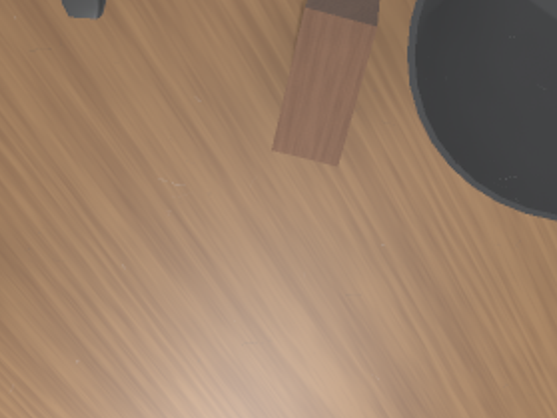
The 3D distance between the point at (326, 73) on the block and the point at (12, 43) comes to 14.9 cm.
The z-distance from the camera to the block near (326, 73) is 32.8 cm.
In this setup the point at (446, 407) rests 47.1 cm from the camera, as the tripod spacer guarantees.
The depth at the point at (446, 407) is 47.1 cm.
